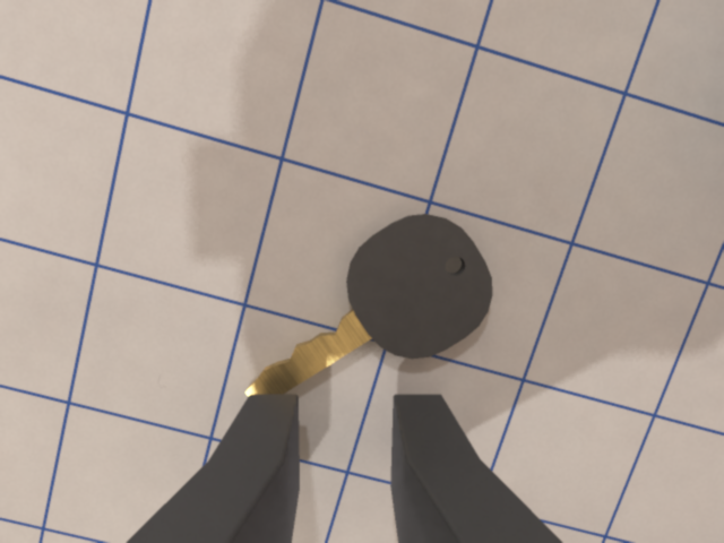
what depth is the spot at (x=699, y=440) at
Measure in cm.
10.7 centimeters

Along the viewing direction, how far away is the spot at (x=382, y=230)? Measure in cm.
9.5 centimeters

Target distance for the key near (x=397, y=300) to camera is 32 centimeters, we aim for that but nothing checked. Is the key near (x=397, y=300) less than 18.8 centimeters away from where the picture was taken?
Yep

